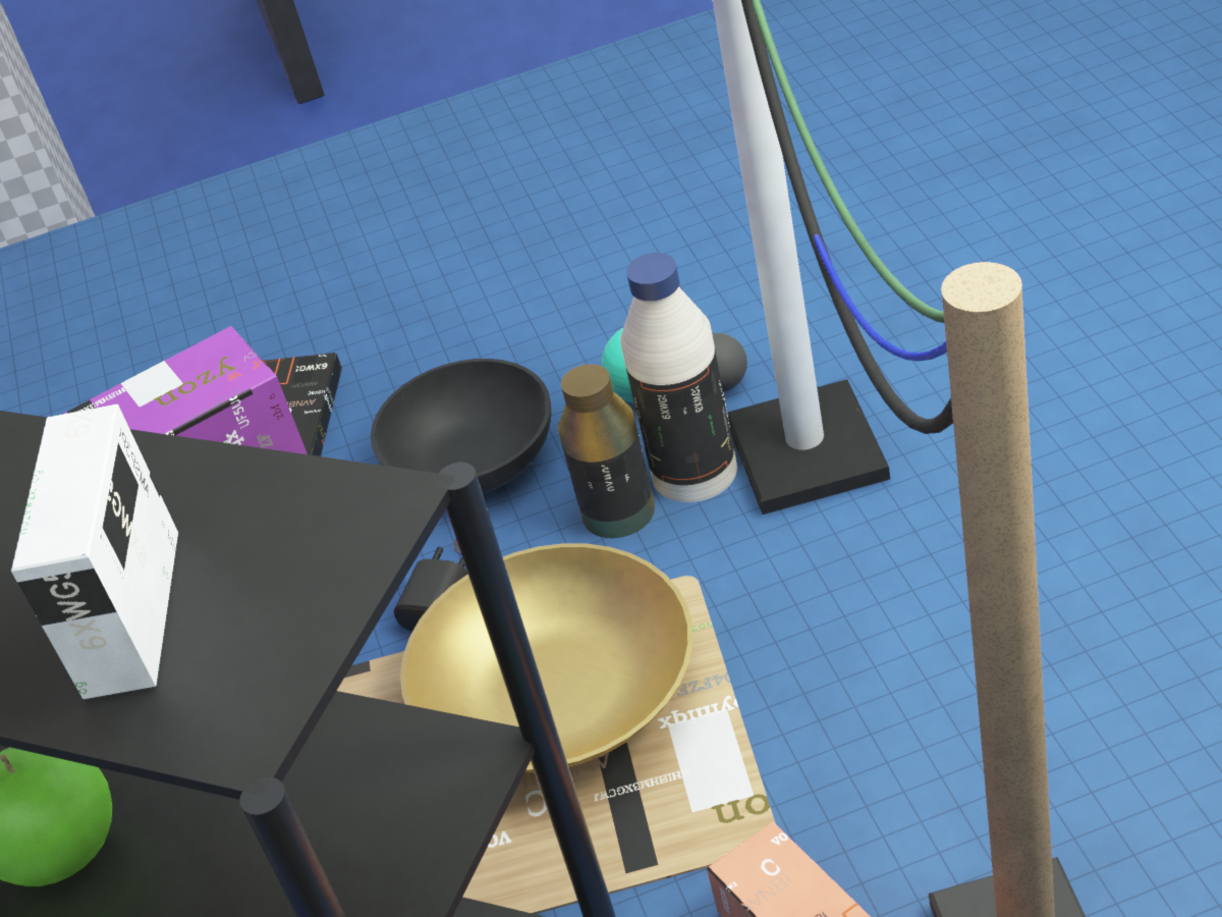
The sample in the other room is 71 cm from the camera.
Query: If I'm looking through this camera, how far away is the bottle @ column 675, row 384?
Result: 116.9 cm.
